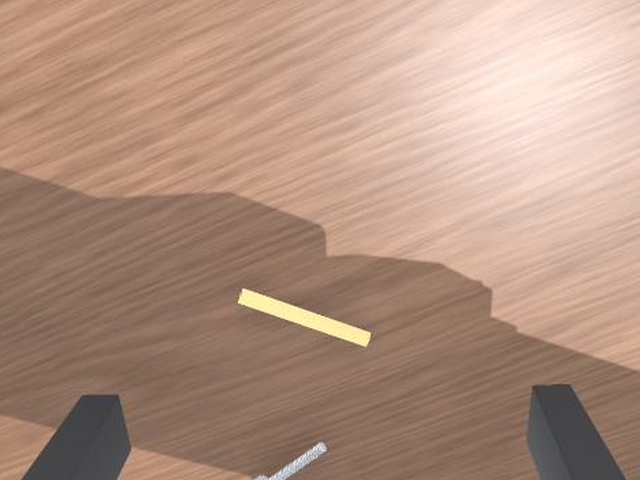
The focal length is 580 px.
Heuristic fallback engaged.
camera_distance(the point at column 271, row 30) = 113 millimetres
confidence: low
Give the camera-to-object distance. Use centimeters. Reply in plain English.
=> I'd say 12.4 cm.
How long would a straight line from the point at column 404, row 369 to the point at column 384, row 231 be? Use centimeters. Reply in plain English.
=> Roughly 4.3 cm in a straight line.
